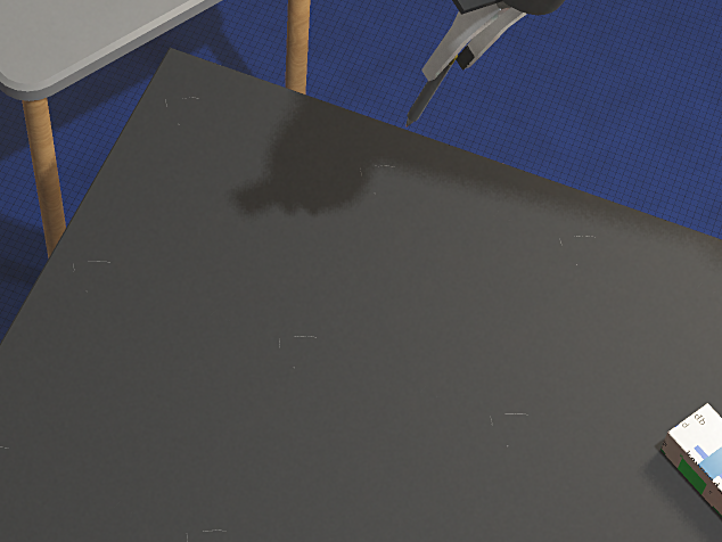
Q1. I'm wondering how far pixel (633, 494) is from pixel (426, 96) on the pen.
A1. 1.3 feet.

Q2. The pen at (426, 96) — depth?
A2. 4.9 feet.

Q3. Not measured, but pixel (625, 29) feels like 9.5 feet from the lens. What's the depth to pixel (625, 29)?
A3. 9 feet.

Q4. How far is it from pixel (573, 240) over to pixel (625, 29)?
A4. 3.5 feet.

